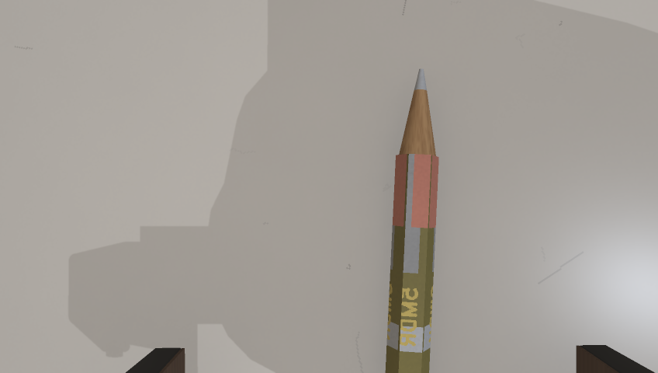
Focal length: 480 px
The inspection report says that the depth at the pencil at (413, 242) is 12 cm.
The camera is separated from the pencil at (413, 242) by 12 cm.
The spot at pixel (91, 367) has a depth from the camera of 13 cm.
